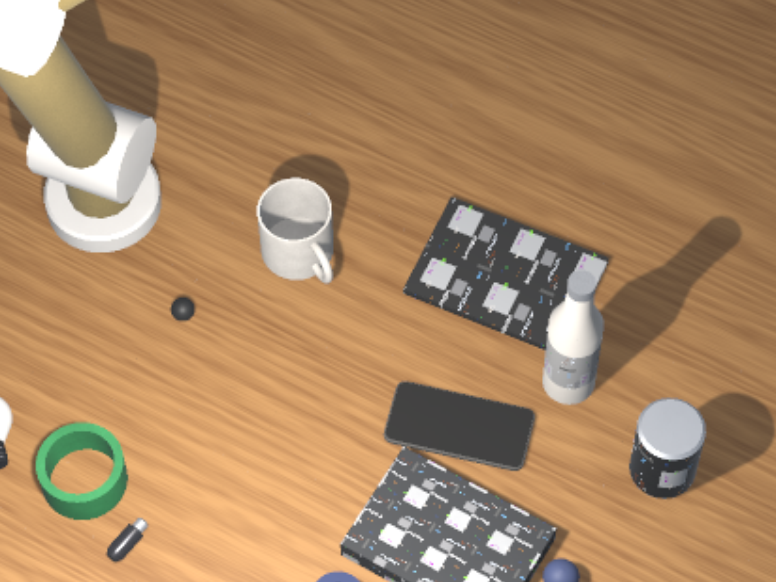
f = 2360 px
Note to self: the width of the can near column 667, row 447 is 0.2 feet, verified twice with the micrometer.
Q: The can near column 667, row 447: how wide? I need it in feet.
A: 0.2 feet.
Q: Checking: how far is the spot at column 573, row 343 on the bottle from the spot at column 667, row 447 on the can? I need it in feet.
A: 0.4 feet.
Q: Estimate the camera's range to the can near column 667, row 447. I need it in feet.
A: 7.2 feet.
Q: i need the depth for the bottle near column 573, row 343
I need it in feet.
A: 7.3 feet.
